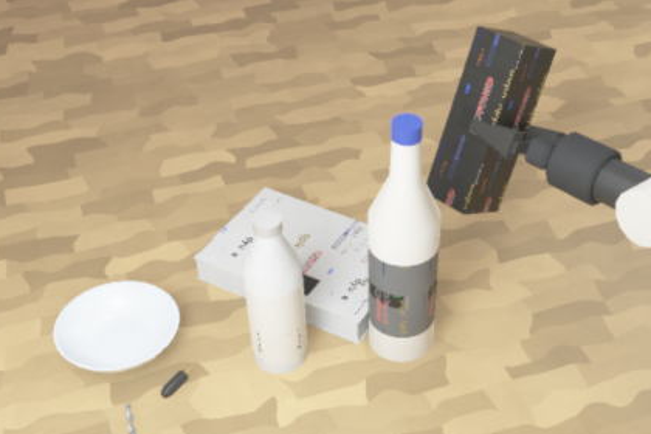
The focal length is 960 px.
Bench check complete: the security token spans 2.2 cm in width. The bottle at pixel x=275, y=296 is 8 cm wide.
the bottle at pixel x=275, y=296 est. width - 8 cm
